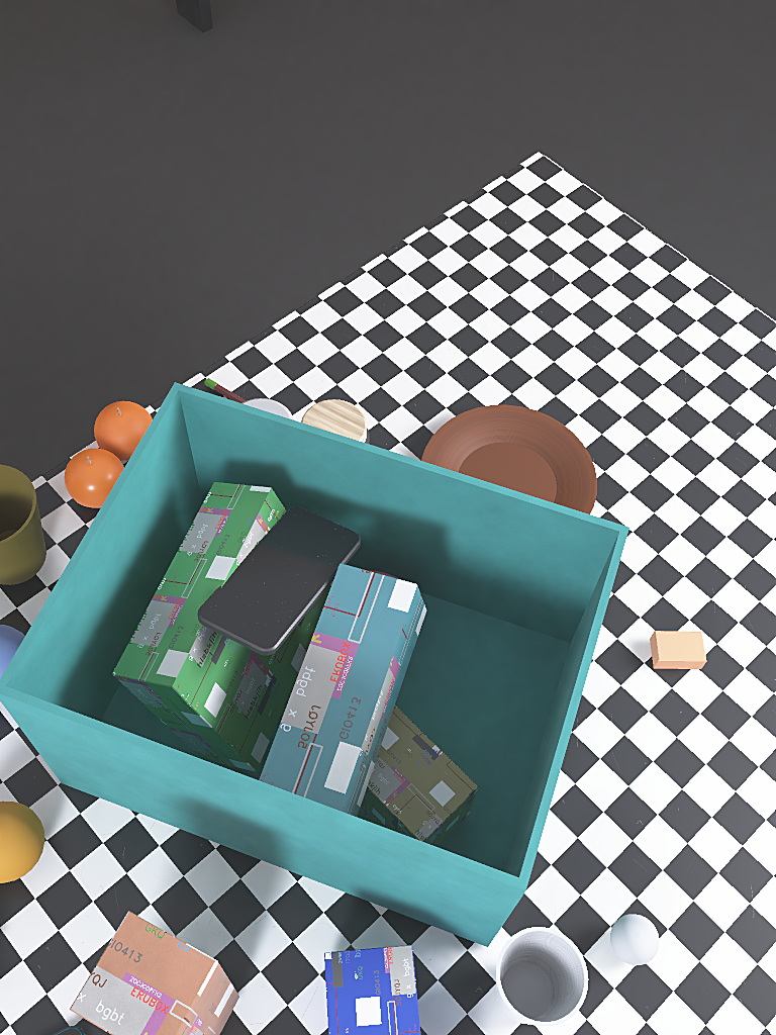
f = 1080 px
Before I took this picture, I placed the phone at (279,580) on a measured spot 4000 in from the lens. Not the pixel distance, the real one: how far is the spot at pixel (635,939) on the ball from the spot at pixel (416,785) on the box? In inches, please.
about 8.5 in
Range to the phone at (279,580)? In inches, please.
Roughly 35.1 in. The 4000 in figure must have the wrong number or unit.
